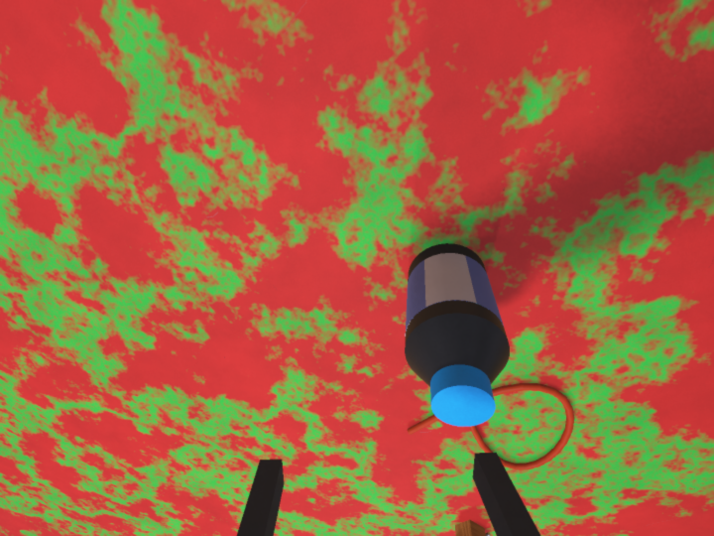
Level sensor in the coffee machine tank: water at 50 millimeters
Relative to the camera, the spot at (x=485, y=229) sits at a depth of 246 millimeters.
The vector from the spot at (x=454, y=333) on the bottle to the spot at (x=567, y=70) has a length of 156 millimeters.
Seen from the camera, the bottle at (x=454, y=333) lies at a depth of 182 millimeters.
